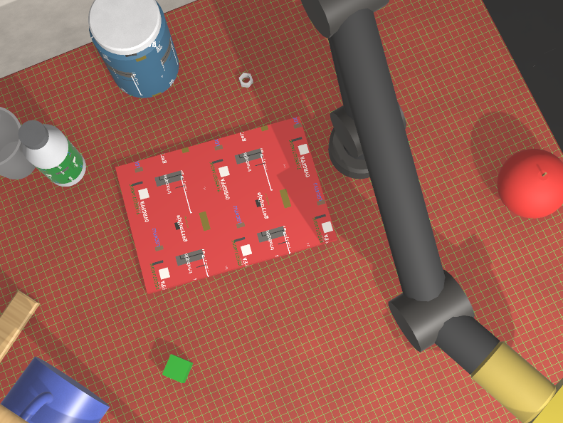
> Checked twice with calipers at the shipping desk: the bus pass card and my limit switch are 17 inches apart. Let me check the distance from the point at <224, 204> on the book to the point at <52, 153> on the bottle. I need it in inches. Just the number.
8.5
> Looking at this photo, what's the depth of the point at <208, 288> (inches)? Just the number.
39.1
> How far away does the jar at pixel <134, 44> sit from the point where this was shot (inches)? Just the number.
35.5
